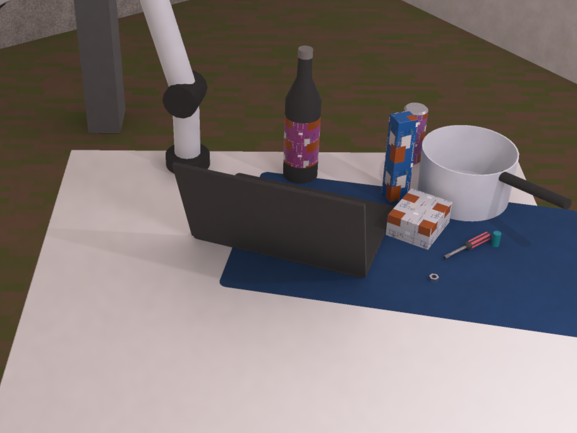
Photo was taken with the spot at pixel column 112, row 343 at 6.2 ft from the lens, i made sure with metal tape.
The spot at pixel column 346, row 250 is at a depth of 6.6 ft.
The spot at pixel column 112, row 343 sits 6.2 ft from the camera.
